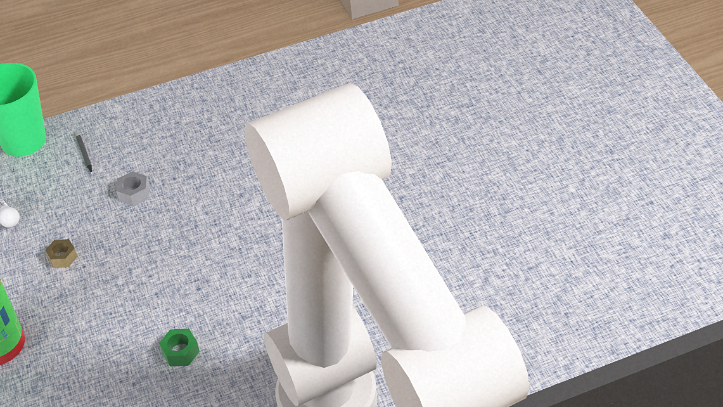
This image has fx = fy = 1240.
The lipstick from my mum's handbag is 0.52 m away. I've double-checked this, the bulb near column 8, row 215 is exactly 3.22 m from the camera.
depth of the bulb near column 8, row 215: 3.22 m.
